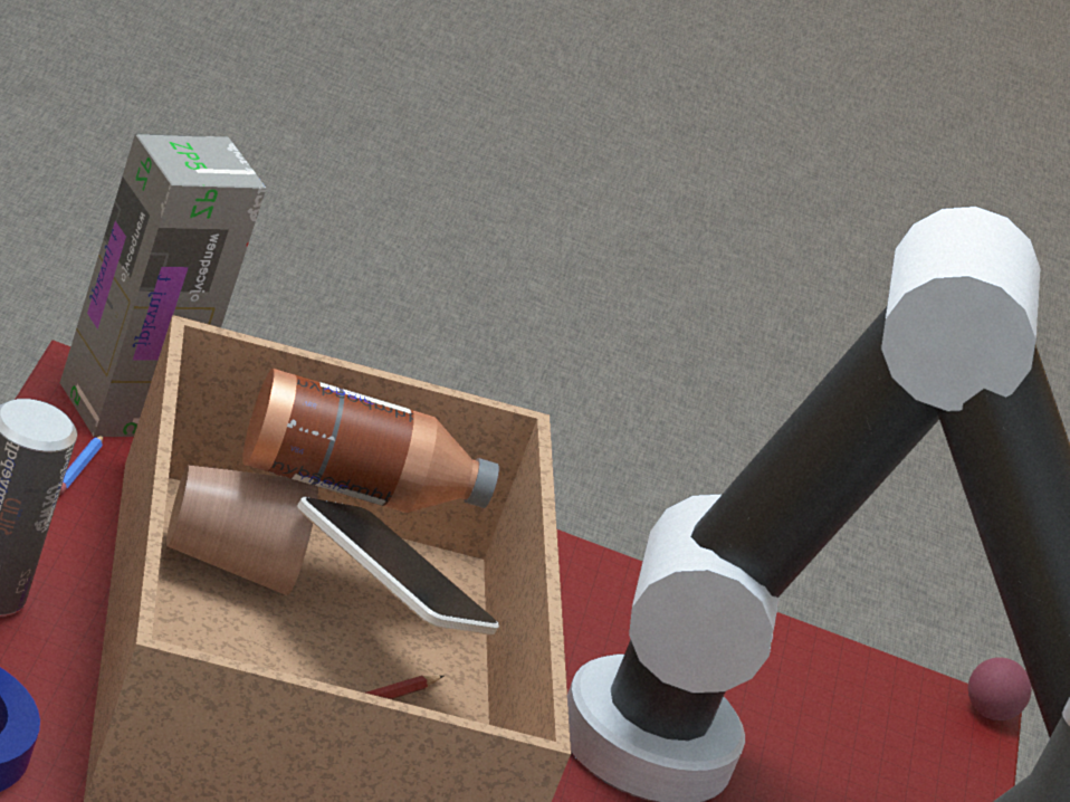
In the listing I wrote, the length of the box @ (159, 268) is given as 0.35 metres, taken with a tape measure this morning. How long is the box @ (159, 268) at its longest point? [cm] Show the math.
Physical span = 35.0 cm (your figure)
So the length is 35.0 cm.
